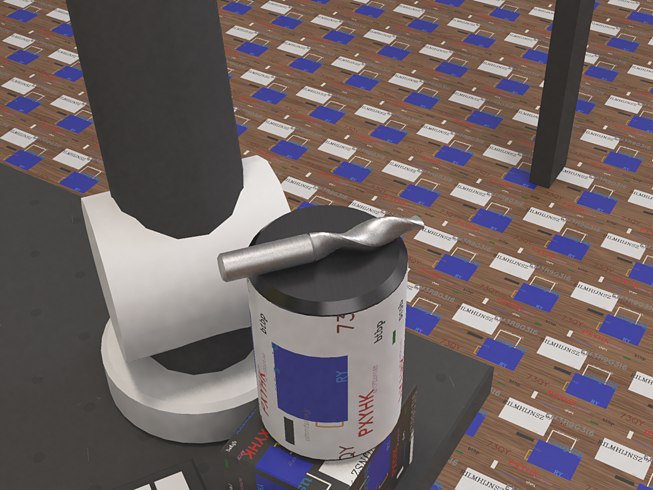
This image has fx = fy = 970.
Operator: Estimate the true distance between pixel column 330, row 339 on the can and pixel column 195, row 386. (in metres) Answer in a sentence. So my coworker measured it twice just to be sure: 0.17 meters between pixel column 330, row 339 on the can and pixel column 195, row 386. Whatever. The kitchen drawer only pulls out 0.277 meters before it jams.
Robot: The stated value is 0.17 meters.
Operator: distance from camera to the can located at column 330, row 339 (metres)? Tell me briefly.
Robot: Depth: 0.421 meters.
